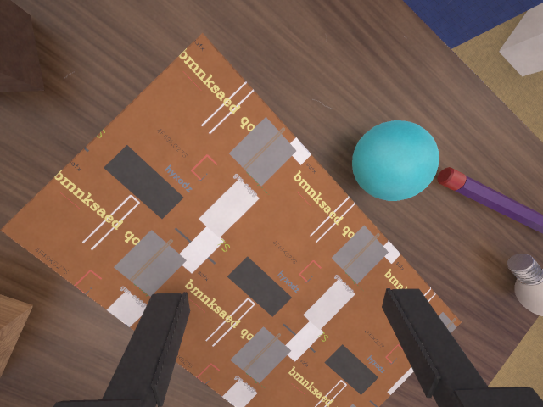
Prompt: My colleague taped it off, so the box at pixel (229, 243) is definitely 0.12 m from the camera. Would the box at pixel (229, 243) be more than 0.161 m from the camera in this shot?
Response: no

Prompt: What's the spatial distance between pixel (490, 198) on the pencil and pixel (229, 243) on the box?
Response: about 0.152 m

